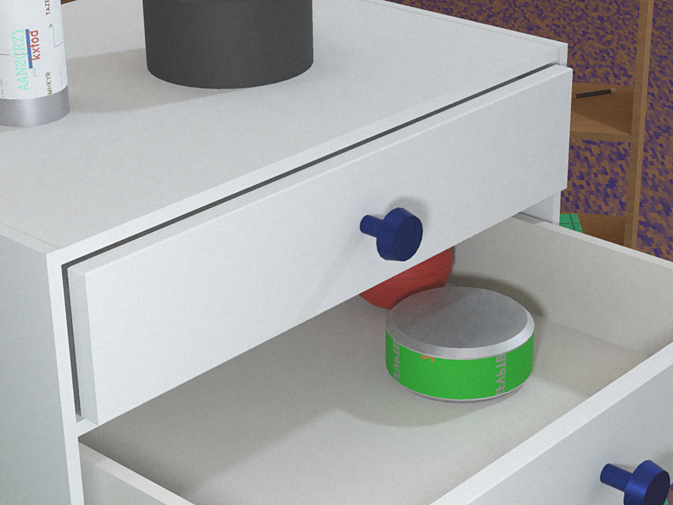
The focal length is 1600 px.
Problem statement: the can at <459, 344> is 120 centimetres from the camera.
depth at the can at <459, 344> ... 120 centimetres
